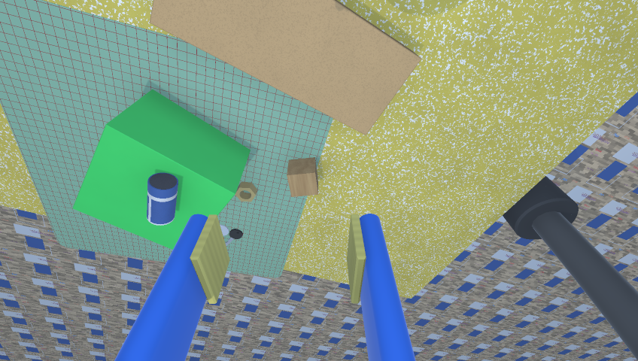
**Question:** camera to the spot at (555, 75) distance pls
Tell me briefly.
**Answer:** Maybe 321 mm.

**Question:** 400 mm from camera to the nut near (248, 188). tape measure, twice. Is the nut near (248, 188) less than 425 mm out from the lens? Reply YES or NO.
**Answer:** YES

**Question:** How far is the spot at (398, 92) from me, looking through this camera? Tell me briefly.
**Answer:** The camera is 335 mm from the spot at (398, 92).

